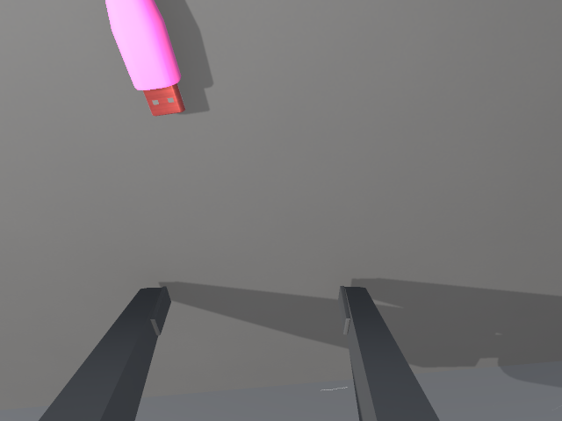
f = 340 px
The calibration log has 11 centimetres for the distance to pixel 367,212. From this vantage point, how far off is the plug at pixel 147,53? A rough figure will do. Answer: roughly 7 centimetres
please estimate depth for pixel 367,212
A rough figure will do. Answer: 11 centimetres
